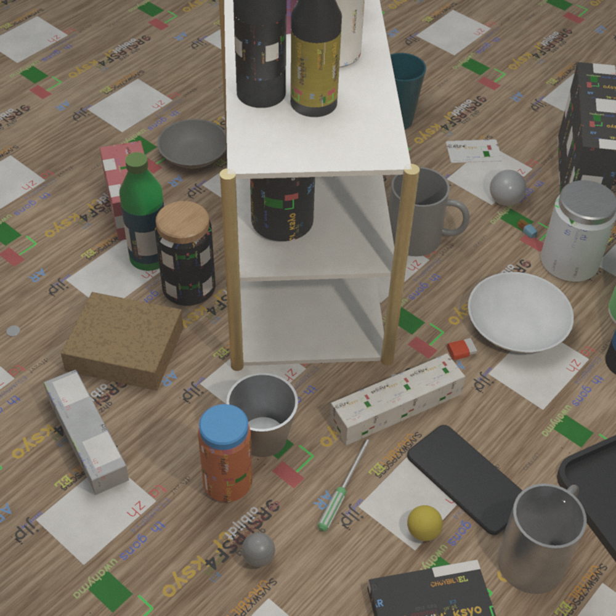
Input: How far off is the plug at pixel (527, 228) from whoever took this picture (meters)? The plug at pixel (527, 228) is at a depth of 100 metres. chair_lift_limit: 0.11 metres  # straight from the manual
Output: I think there's been a mix-up: it looks like 1.6 metres, not 100 metres.
